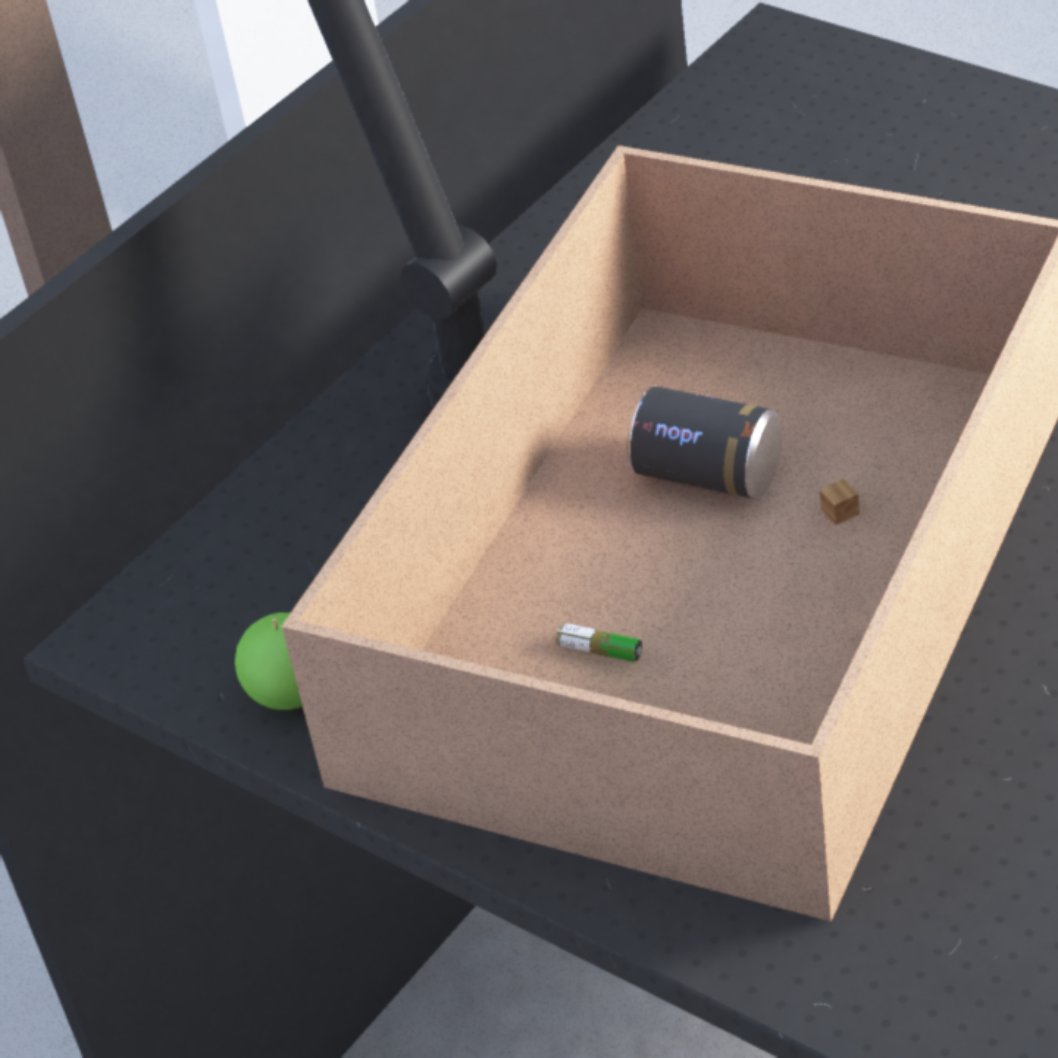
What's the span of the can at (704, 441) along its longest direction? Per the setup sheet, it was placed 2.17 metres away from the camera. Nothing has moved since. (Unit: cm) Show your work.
Depth = 217.0 cm (your figure)
Edge pixels: (630, 427), (780, 457)
Span in the image = sqrt((780 - 630)^2 + (457 - 427)^2) = 153 px
Focal length: about 2640 px
Actual span = depth * span in the image / focal length = 217.0 * 153 / 2640 = 12.6 cm
